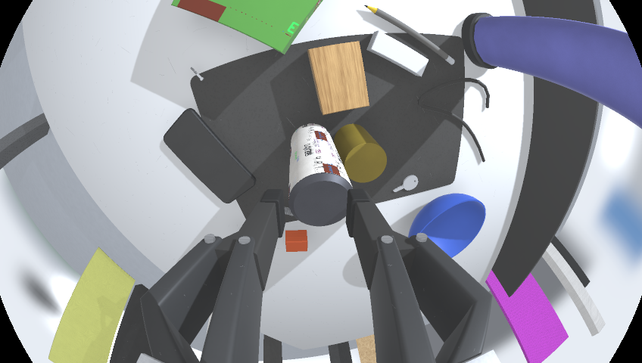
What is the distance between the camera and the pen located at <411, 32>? 200 mm.
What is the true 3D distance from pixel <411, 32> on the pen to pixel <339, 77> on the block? 116 mm.
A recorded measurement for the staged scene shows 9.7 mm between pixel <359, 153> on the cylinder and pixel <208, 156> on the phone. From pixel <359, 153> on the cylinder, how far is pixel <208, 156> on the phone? 9.7 mm can't be right. It looks like about 199 mm.
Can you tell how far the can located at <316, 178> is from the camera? 152 mm.
